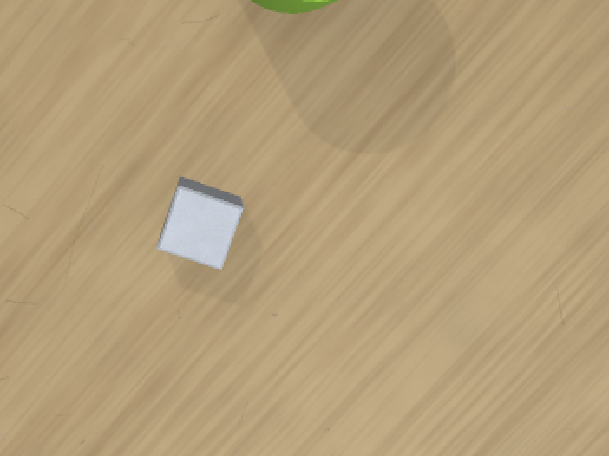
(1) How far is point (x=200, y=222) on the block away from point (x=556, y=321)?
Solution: 21.8 centimetres
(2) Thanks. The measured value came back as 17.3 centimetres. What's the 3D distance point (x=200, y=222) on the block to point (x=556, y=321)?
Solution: Based on your figure, 17.3 centimetres.
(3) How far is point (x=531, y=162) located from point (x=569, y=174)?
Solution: I get 1.9 centimetres.
